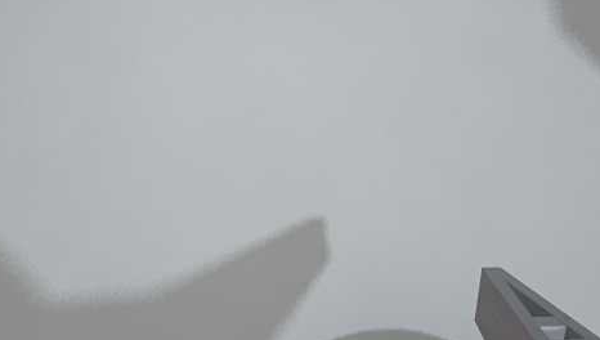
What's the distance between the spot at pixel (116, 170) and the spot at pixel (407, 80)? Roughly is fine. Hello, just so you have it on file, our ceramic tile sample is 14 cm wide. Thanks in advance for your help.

Straight line: 7 cm.

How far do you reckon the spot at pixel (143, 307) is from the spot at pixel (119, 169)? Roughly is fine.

Around 3 cm.

